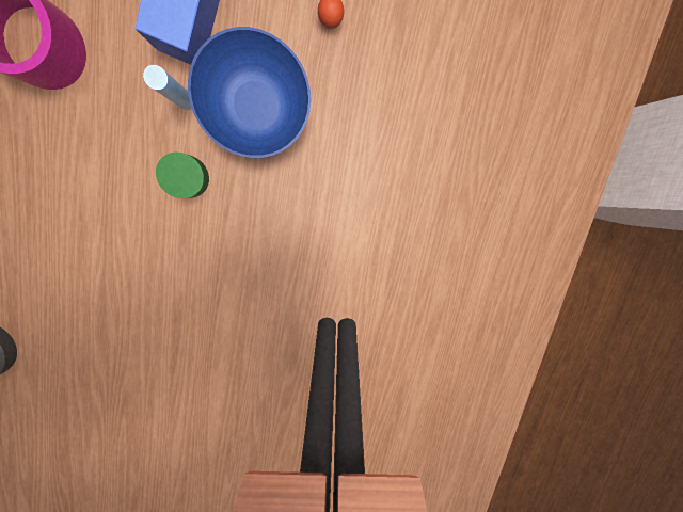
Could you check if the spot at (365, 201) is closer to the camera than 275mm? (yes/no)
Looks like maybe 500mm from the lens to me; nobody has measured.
no
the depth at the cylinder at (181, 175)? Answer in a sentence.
Measured from the camera, the cylinder at (181, 175) is 359mm away.
